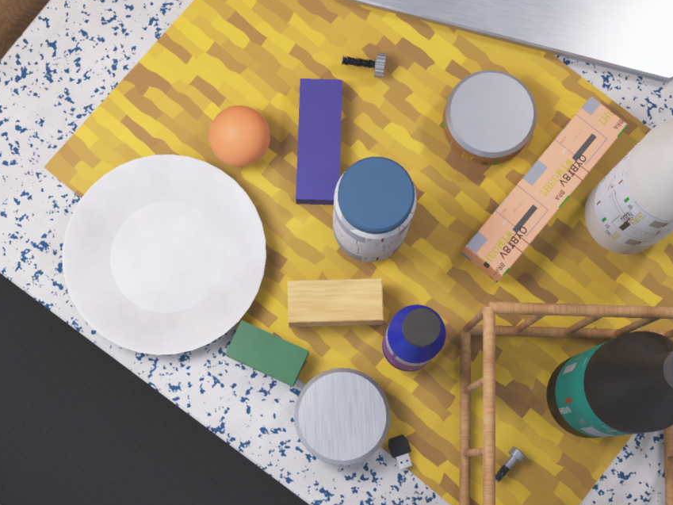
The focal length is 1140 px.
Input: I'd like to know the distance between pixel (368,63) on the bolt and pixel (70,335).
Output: 870 millimeters
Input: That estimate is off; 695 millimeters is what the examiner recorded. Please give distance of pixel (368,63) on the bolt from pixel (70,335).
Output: 695 millimeters
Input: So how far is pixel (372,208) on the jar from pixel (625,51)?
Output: 265 millimeters
